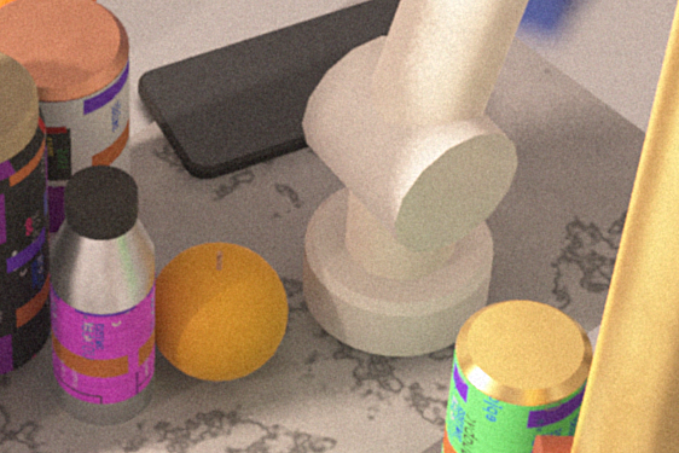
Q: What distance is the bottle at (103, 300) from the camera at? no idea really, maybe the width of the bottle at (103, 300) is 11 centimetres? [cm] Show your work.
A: Real span ≈ 4.3 cm
Endpoints: (51, 295), (154, 295)
Span in the image = 154 - 51 = 103 px
Focal length ≈ 2980 px
Distance from the camera = focal length · real span / span in the image = 2980 · 4.3 / 103 = 124.4 cm
